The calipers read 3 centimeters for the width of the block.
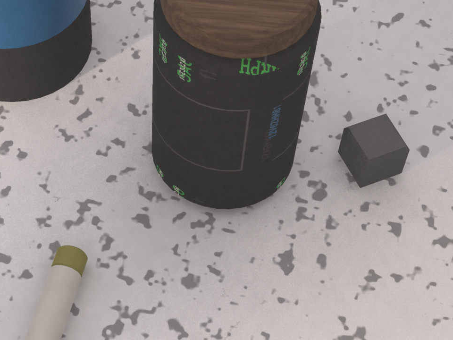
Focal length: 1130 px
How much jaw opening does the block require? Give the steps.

Physical span = 3.0 cm (given)
So the width is 3.0 cm.
